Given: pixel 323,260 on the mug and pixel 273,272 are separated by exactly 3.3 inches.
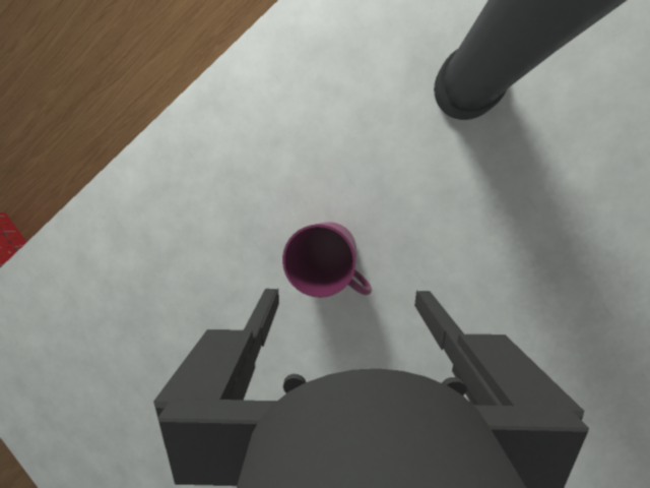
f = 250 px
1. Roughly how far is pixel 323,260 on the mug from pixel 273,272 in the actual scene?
3.3 inches
